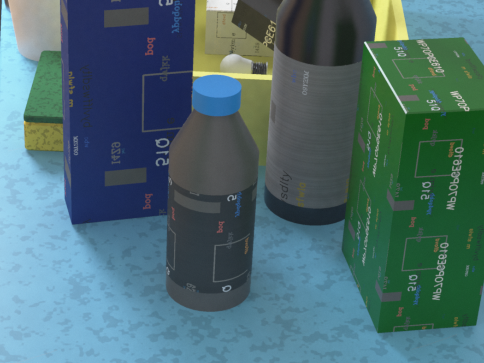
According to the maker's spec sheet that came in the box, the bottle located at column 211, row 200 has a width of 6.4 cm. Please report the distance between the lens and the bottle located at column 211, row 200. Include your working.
True size = 6.4 cm (given)
Endpoints: (168, 190), (256, 195)
Size in pixels = √((256 − 168)² + (195 − 190)²) = 88 px
Focal length ≈ 1360 px
Distance = focal length × true size ÷ size in pixels = 1360 × 6.4 ÷ 88 = 98.9 cm
